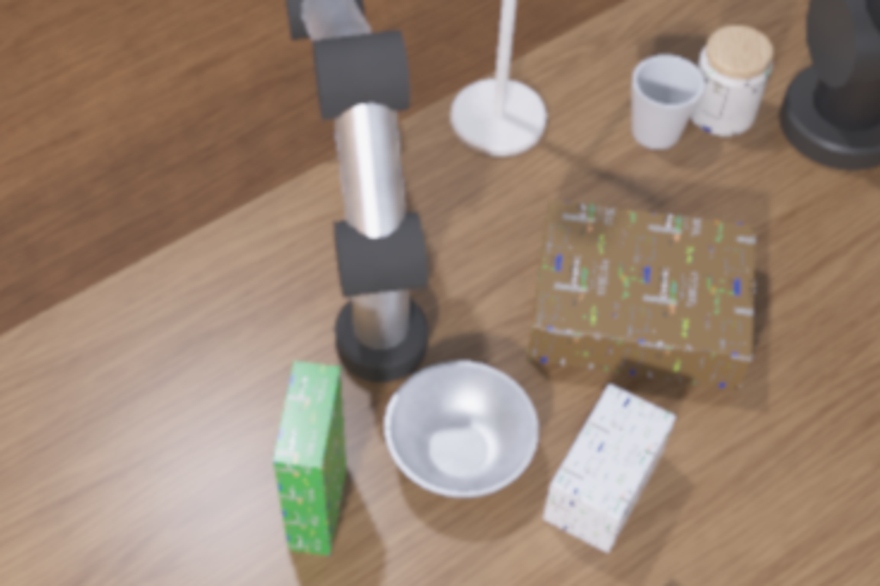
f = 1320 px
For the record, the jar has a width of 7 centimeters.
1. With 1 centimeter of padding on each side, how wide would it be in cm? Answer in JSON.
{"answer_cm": 9}
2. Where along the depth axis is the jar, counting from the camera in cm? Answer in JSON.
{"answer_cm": 146}
